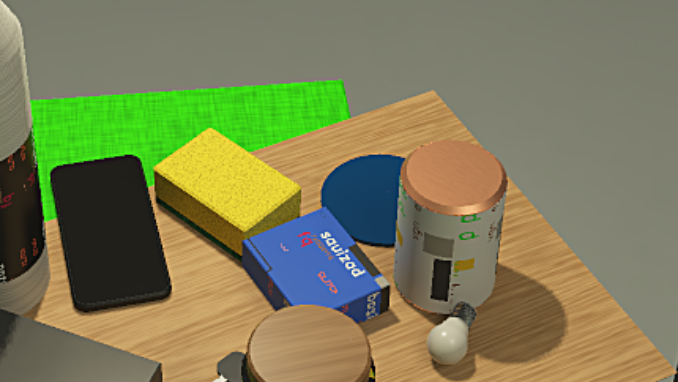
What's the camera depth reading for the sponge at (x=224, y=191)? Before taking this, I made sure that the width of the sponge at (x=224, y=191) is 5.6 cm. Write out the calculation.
Physical size ≈ 5.6 cm (from the question)
Edge pixels: (199, 230), (251, 155)
Size in the image = sqrt((251 - 199)^2 + (230 - 155)^2) = 91 px
Focal length ≈ 1680 px
Distance = focal length * physical size / size in the image = 1680 * 5.6 / 91 = 103.4 cm
